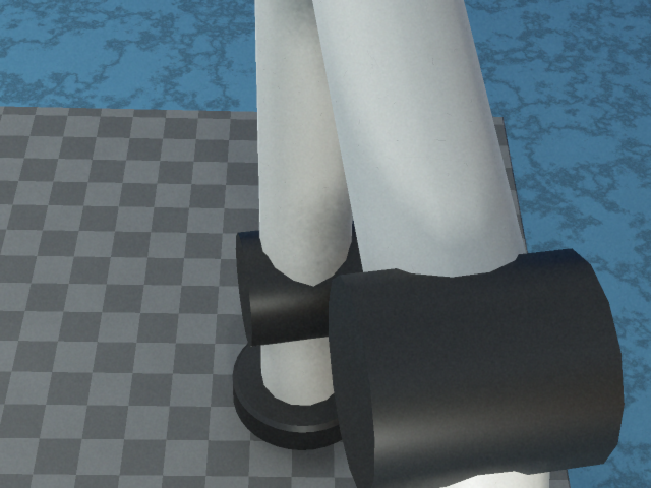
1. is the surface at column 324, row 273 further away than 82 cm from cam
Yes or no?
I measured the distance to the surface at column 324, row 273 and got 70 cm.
no
